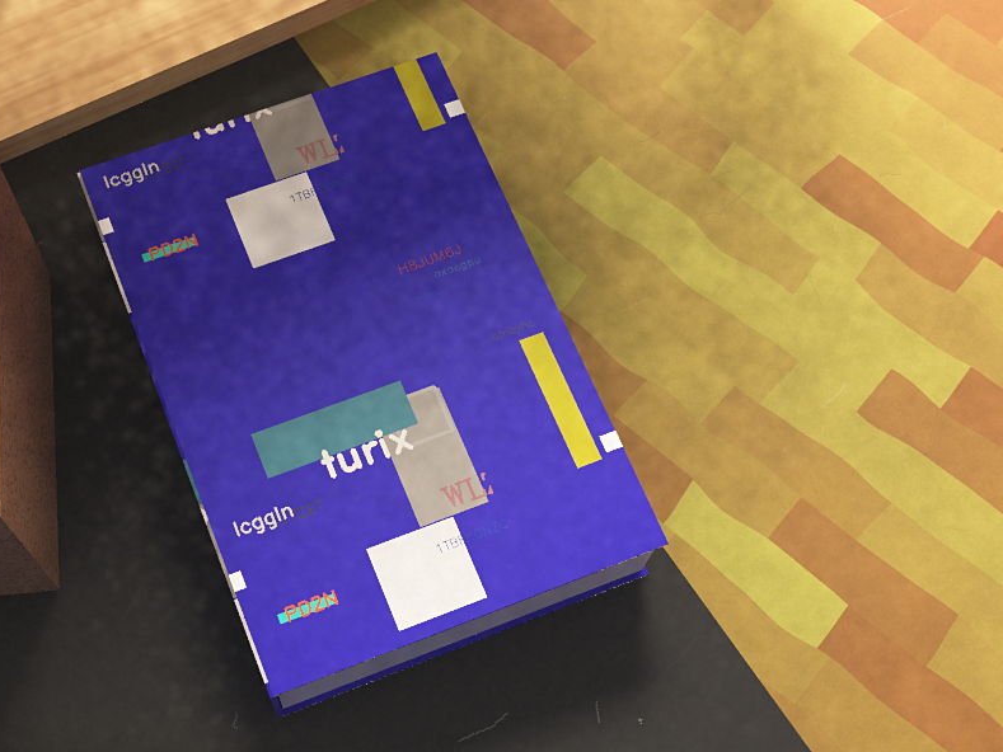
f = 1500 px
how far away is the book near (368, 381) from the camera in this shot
Roughly 45.4 cm.
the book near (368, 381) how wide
Roughly 12.4 cm.
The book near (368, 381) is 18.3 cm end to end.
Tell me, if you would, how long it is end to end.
18.3 cm.
